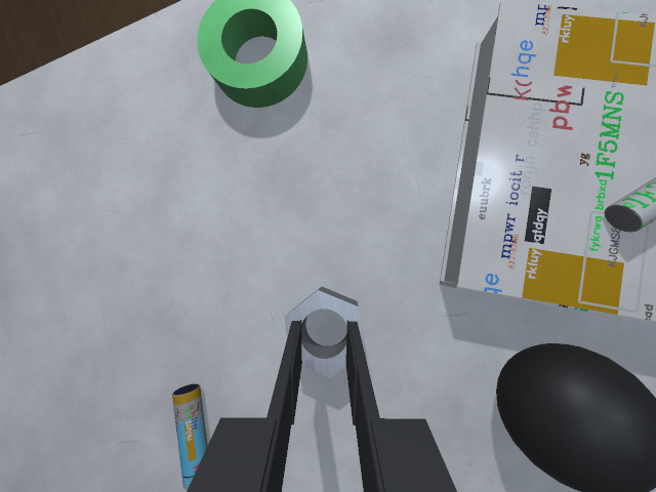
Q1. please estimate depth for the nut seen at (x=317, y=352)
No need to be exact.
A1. 15 cm.

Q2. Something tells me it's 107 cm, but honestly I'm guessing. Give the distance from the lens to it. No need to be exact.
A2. 15 cm.

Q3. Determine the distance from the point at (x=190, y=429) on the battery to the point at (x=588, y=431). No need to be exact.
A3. 18 cm.

